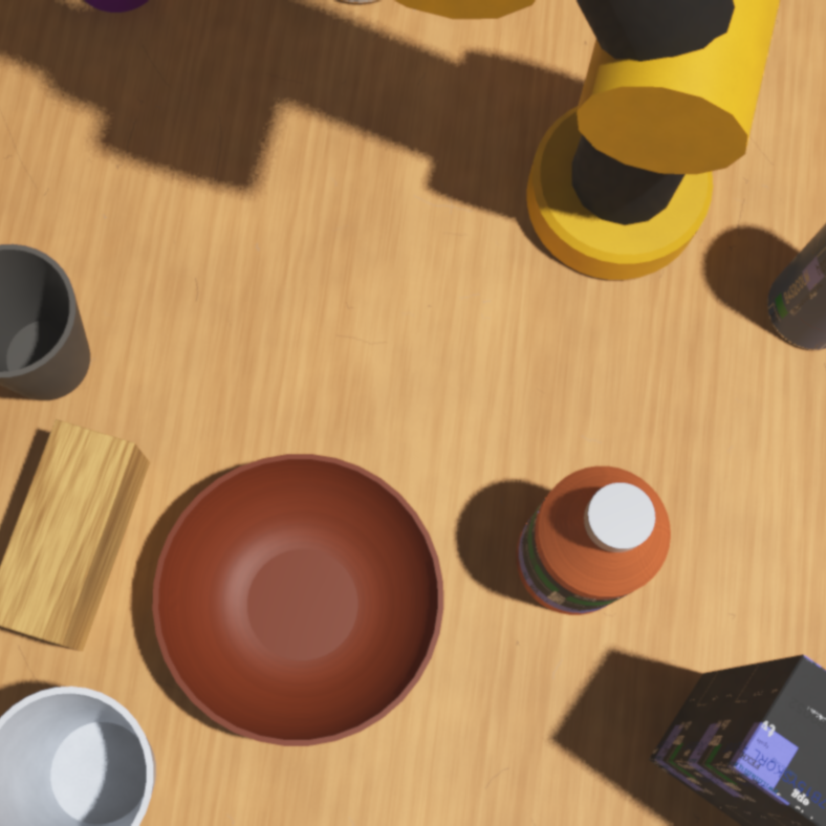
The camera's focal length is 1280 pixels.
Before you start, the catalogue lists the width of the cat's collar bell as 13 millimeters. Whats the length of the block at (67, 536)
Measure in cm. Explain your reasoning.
Distance ≈ 67.2 cm
Opposite edges: (31, 635), (103, 433)
Apparent size = √((103 − 31)² + (635 − 433)²) = 214 px
True size = distance × apparent size ÷ focal length = 67.2 × 214 ÷ 1280 = 11.2 cm
